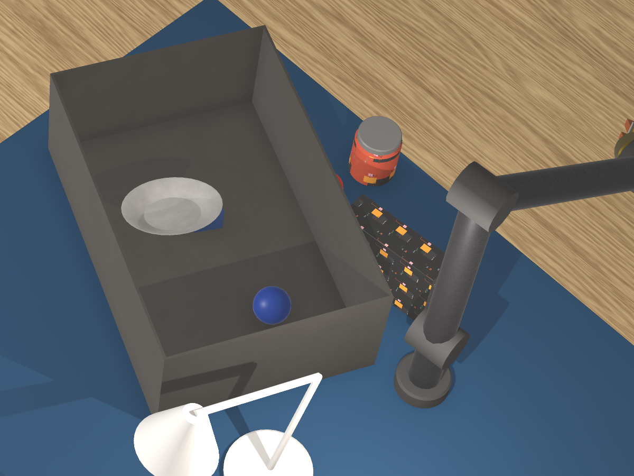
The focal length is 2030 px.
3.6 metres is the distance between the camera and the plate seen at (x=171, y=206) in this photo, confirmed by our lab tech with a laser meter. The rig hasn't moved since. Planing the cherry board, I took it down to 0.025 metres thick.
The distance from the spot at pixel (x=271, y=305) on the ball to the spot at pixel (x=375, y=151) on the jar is 0.36 metres.
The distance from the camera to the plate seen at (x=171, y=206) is 3.6 metres.
